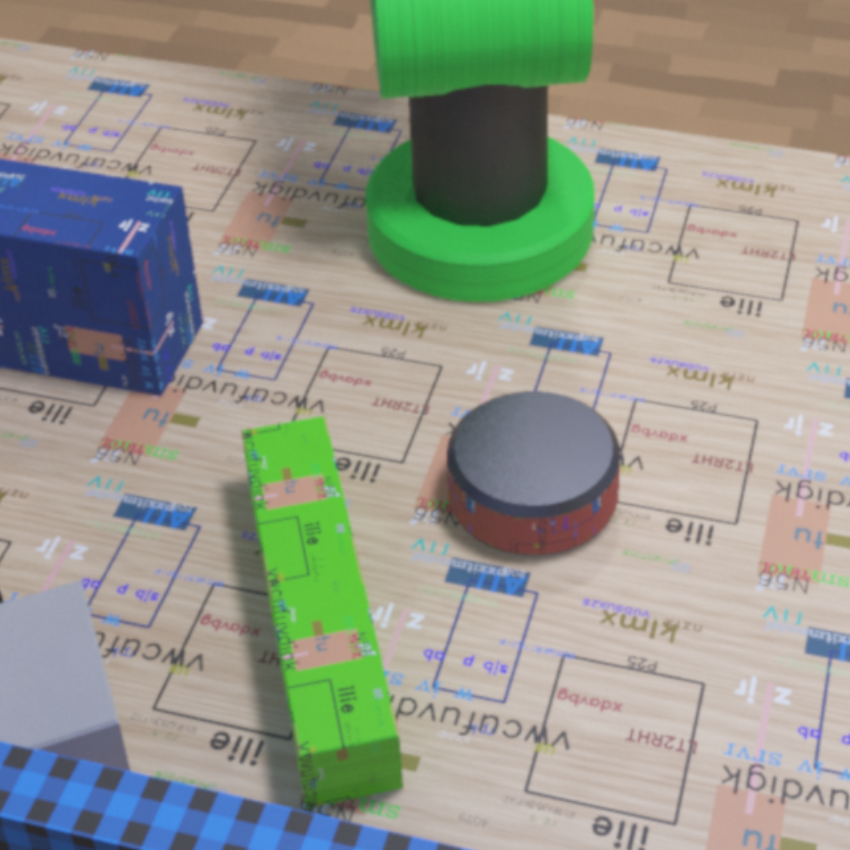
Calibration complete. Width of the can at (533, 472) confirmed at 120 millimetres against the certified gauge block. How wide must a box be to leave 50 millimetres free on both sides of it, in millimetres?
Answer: That comes to 220 millimetres.
